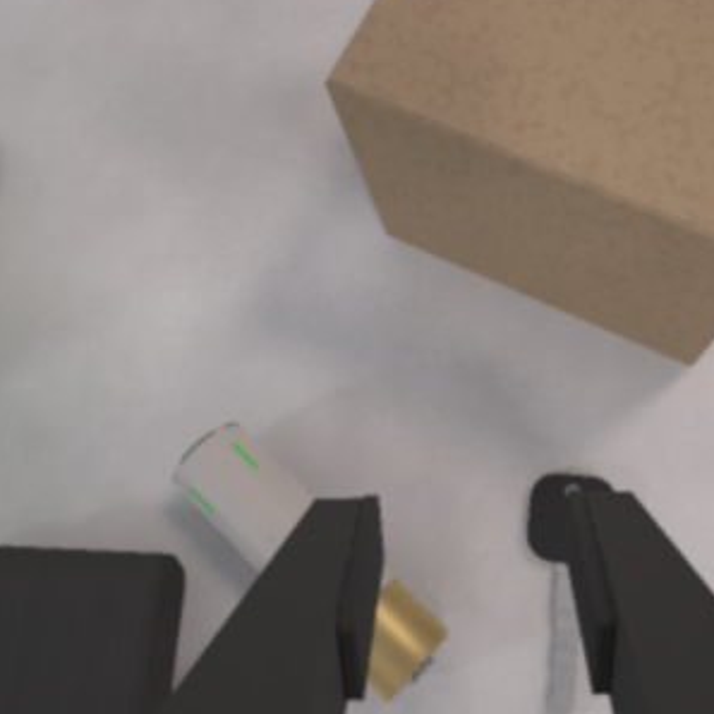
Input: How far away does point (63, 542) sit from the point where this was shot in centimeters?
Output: 18.3 centimetres.
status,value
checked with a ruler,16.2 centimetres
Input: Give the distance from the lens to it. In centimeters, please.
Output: 16.2 centimetres.
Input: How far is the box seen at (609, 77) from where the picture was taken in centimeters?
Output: 10.4 centimetres.
